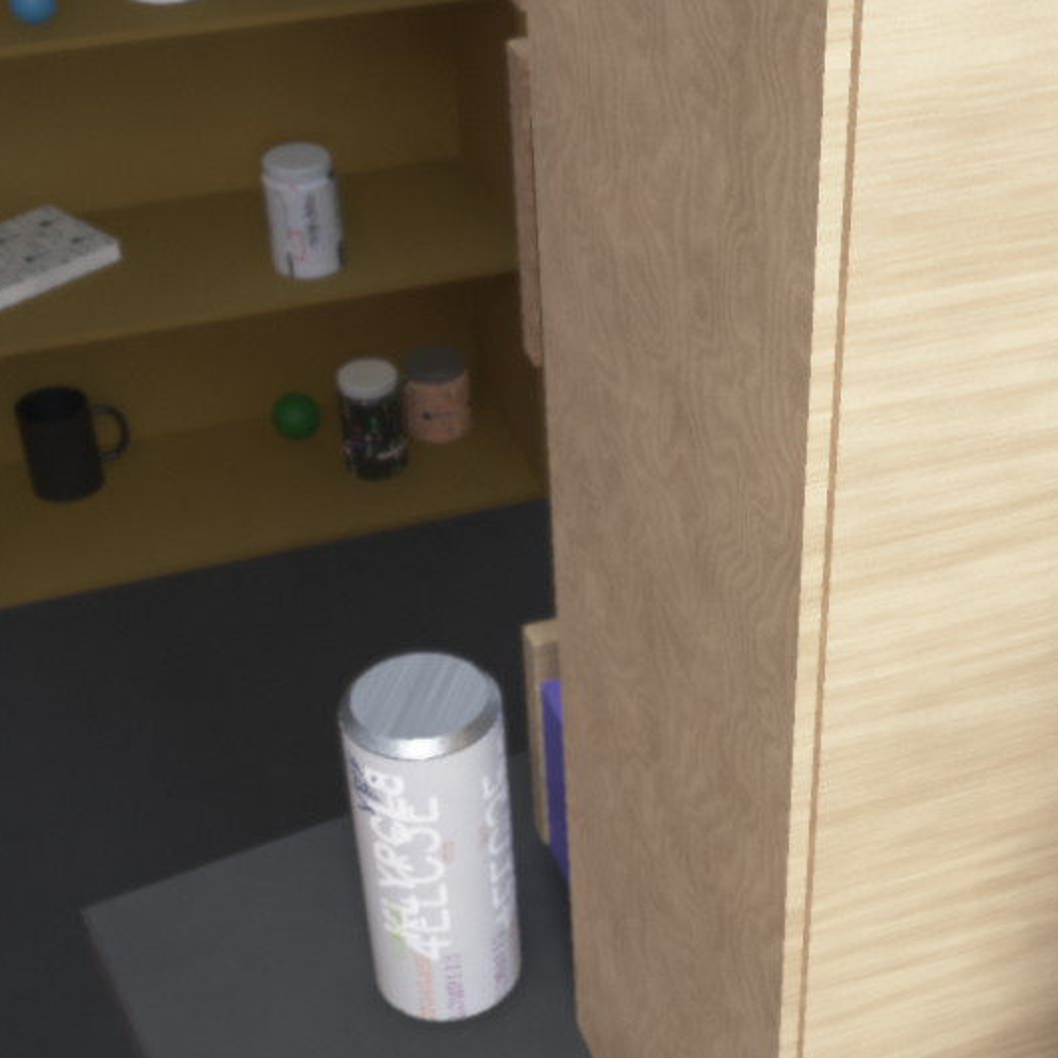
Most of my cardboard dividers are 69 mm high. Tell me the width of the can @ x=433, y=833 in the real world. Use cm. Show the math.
Depth ≈ 66.7 cm
Edge pixels: (360, 847), (509, 826)
Size in pixels = √((509 - 360)² + (847 - 826)²) = 150 px
Focal length ≈ 1980 px
True size = depth · size in pixels / focal length = 66.7 · 150 / 1980 = 5.1 cm
